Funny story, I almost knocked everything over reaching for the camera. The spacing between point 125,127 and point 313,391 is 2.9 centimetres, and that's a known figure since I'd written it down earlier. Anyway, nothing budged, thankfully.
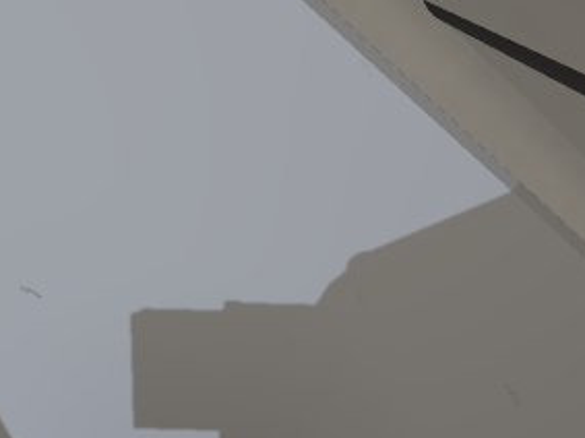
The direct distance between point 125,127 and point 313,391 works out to 2.9 centimetres.
